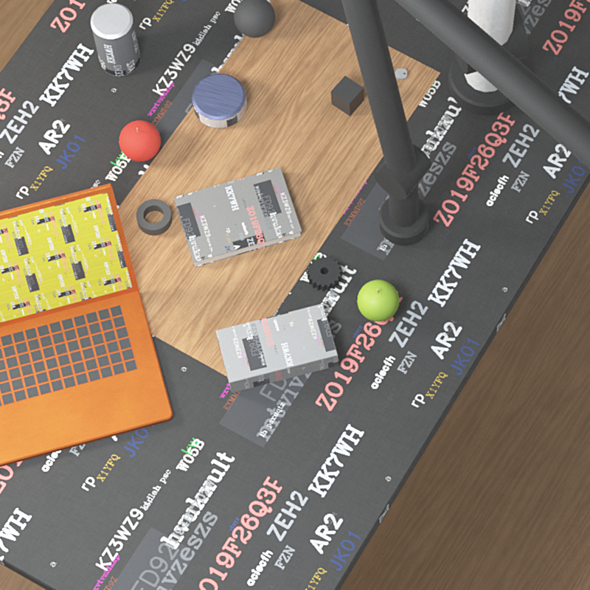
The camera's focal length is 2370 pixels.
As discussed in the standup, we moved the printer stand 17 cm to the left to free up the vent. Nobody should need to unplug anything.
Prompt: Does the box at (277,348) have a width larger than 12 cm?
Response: No

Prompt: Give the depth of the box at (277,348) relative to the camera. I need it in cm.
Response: 356

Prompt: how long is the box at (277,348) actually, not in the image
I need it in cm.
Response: 17

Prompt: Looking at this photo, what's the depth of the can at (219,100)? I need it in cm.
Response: 375

